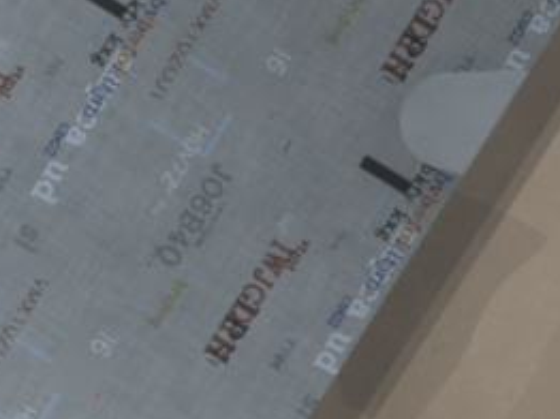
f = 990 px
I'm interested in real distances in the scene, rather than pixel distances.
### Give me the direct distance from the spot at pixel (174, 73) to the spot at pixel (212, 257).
I'd say 0.177 meters.

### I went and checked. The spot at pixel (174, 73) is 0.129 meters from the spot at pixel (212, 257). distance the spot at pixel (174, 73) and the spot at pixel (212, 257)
It's 0.129 meters.

